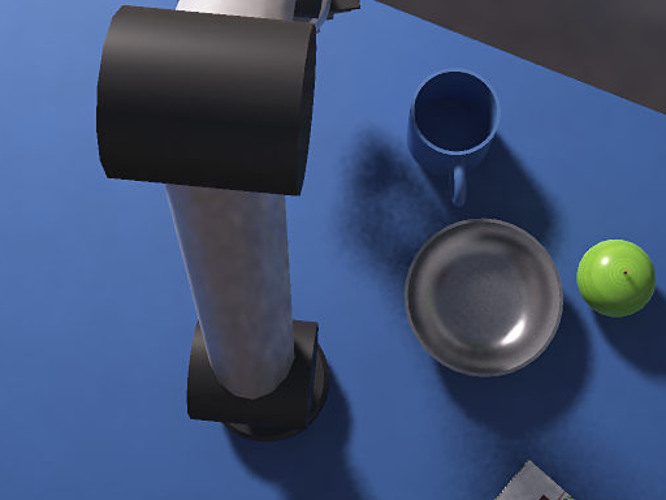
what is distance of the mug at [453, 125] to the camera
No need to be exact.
99 cm
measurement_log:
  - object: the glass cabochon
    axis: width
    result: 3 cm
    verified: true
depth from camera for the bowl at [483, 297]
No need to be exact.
97 cm
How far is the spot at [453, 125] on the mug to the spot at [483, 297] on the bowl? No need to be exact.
16 cm
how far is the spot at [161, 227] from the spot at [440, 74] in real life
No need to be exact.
28 cm
